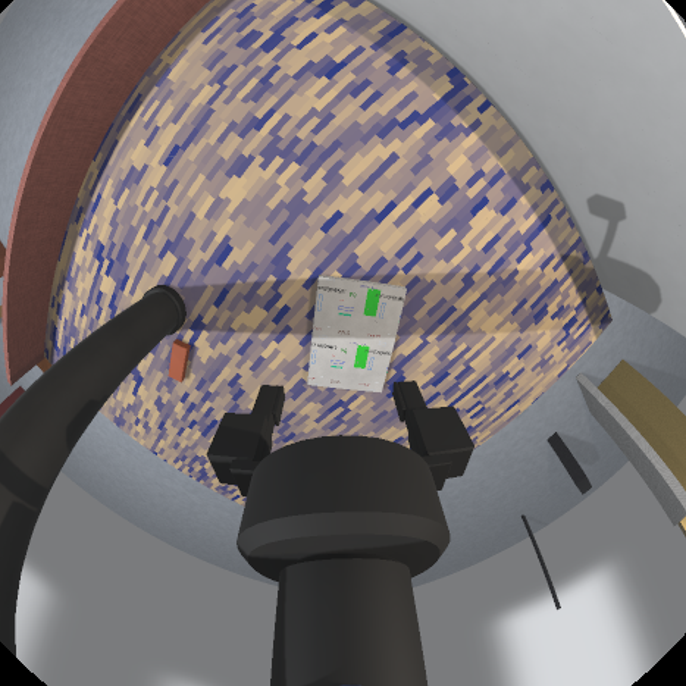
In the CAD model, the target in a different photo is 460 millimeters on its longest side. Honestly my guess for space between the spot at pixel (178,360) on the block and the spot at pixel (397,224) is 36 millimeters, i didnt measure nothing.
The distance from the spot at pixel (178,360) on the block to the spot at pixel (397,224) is 444 millimeters.
